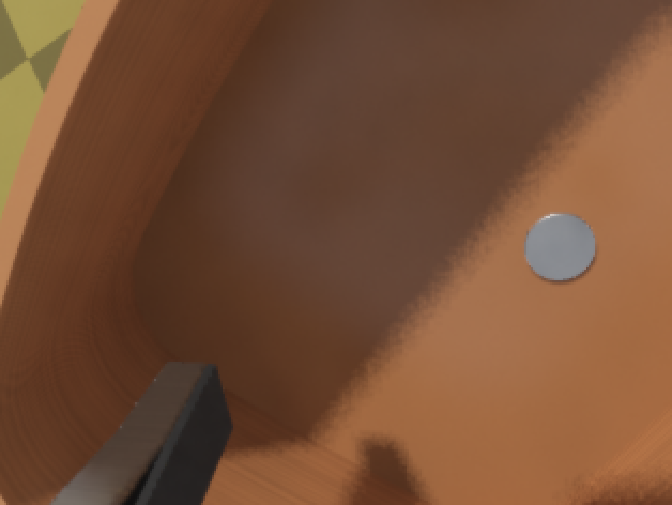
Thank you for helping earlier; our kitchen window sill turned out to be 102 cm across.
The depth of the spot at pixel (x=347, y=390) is 19 cm.
